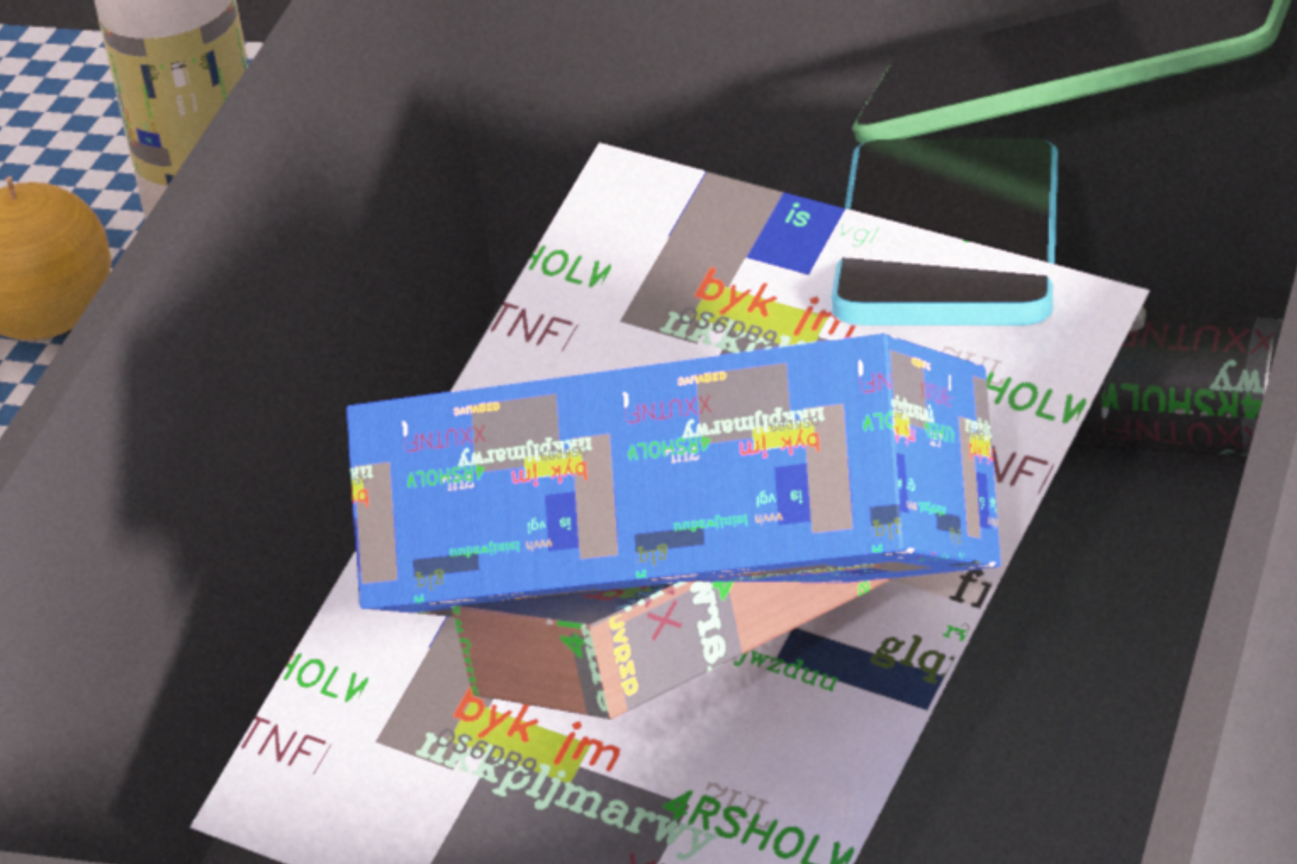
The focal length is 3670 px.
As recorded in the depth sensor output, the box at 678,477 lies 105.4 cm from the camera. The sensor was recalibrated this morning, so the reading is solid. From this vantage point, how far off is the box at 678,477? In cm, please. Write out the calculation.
Depth: about 105.4 cm, as given
There's nothing to calculate: the depth is 105.4 cm.
